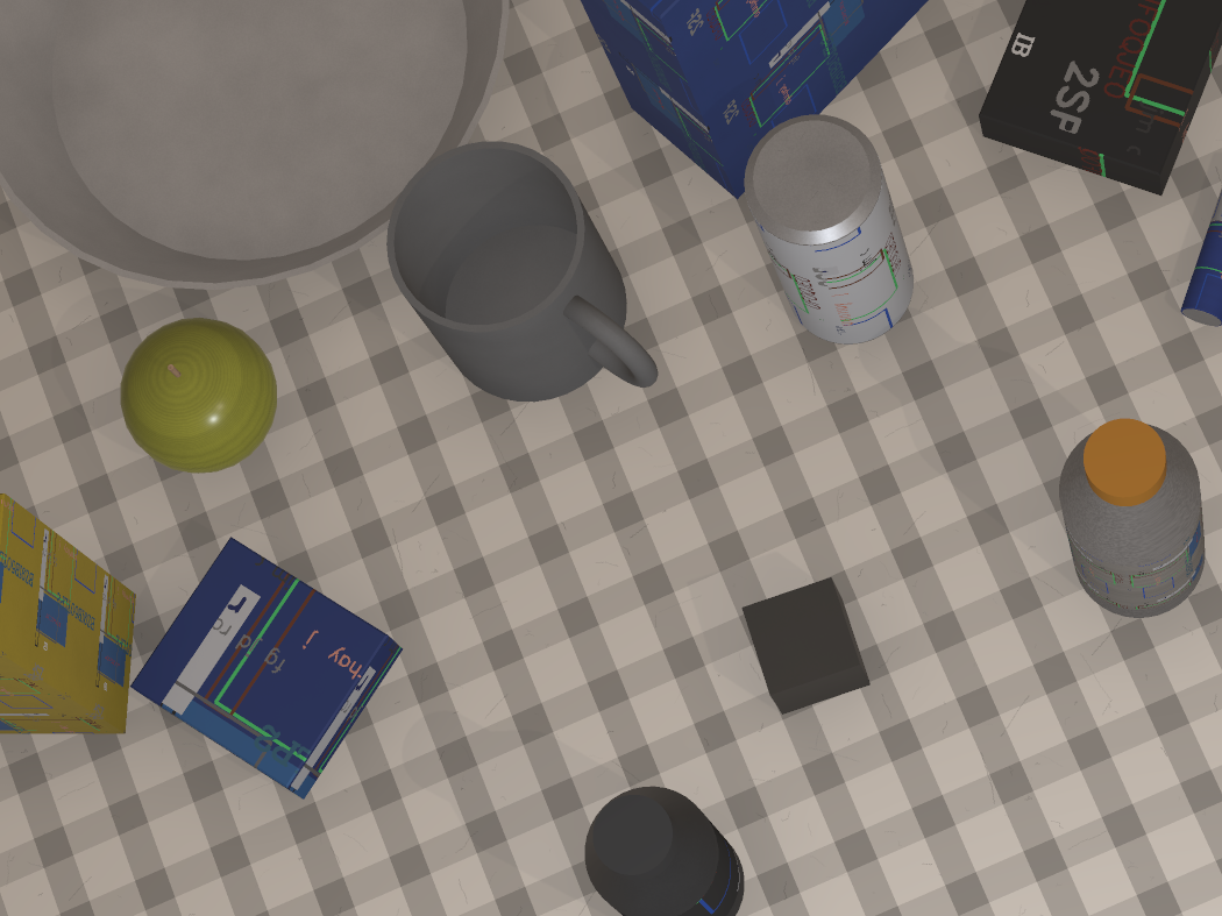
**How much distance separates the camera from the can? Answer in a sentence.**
That's 1.36m.

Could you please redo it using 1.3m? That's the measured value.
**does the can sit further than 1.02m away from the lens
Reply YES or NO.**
YES

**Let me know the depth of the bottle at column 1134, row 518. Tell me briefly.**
1.27m.

